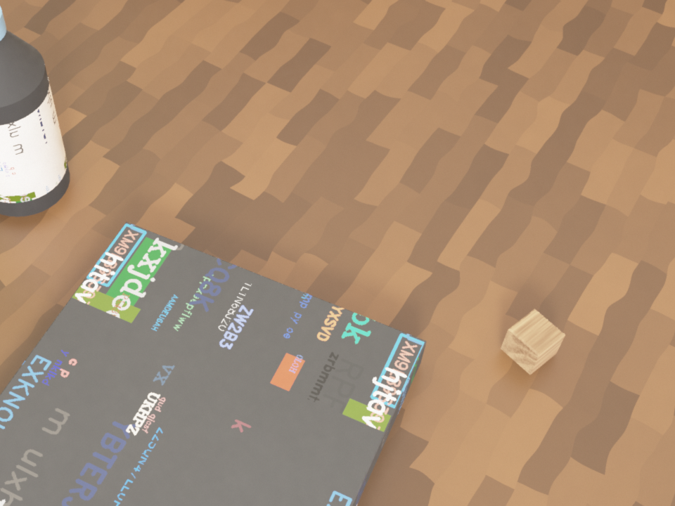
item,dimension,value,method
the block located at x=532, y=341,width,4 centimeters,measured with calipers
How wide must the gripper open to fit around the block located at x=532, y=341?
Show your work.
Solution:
Physical size ≈ 4.0 cm (from the question)
So the width is 4.0 cm.
